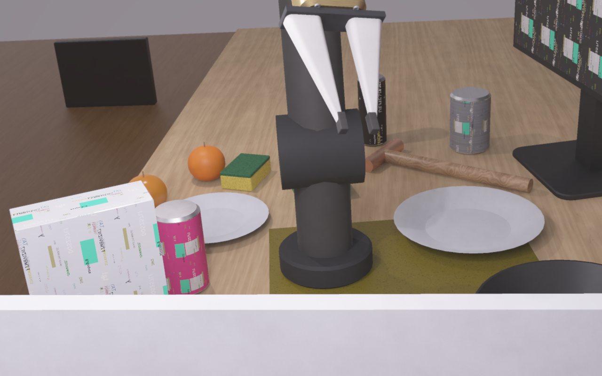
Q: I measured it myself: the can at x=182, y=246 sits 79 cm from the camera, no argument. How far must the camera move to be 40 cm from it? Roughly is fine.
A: 39 cm.
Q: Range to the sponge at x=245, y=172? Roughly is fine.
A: 103 cm.
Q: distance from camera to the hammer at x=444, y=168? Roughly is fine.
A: 103 cm.
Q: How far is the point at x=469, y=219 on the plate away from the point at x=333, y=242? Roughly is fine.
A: 19 cm.
